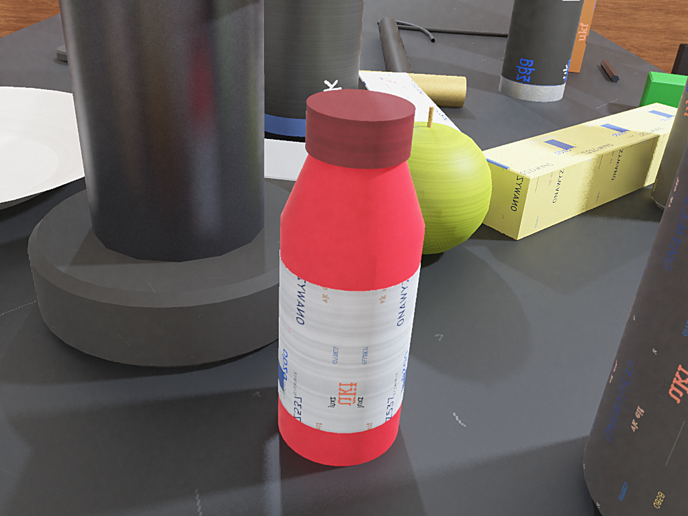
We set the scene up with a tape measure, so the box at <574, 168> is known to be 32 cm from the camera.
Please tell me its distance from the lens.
32 cm.
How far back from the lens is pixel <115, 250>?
22.2 cm.
